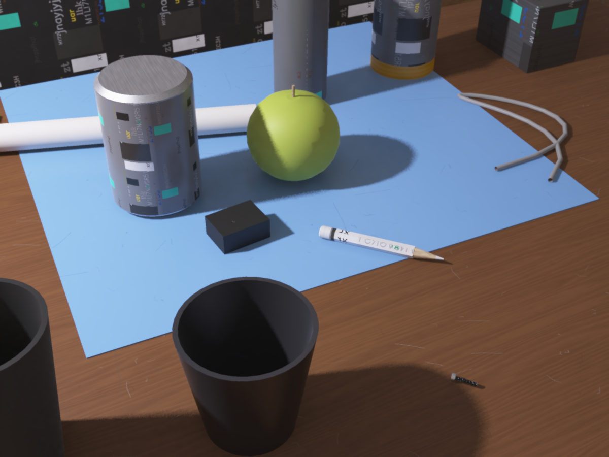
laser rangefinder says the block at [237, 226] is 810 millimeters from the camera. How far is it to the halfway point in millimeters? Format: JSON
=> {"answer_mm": 405}
